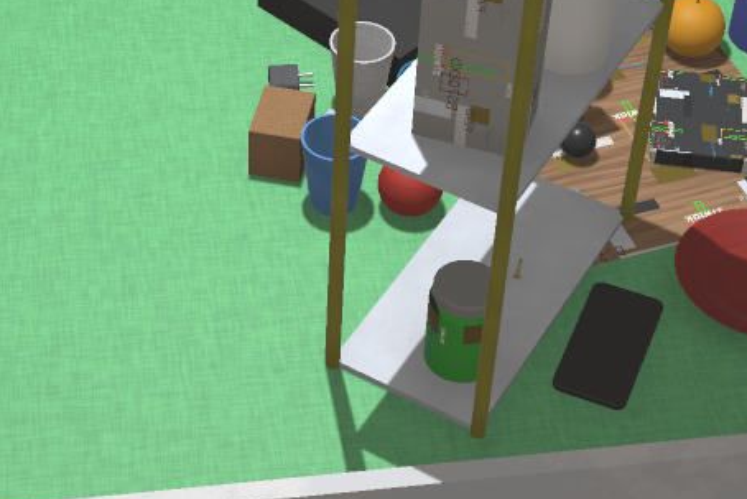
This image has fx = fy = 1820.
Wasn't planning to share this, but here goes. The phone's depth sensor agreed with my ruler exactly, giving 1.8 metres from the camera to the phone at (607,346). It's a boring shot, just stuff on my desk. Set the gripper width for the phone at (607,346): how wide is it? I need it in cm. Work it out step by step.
Depth = 180.0 cm (as stated)
Endpoints: (572, 331), (643, 358)
Apparent span = sqrt((643 - 572)**2 + (358 - 331)**2) = 76 px
True span = depth * apparent span / focal length = 180.0 * 76 / 1820 = 7.5 cm
